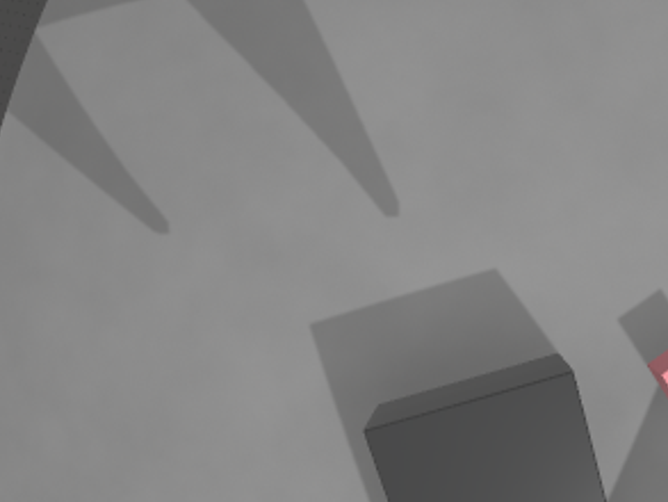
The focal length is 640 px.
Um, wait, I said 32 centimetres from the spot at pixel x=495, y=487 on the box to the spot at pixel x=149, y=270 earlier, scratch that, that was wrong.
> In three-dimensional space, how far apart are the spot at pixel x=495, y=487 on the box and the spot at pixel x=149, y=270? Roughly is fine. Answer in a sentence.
The direct distance between the spot at pixel x=495, y=487 on the box and the spot at pixel x=149, y=270 works out to 18 centimetres.
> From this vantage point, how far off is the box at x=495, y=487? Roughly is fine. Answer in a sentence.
The distance between the lens and the box at x=495, y=487 is 21 centimetres.
